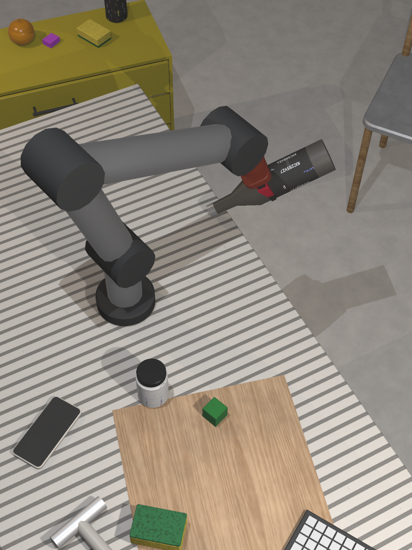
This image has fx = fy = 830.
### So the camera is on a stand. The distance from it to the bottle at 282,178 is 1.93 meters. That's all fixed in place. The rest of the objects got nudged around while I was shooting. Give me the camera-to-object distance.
1.93 meters from the camera.

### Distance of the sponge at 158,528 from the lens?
The depth is 1.54 meters.

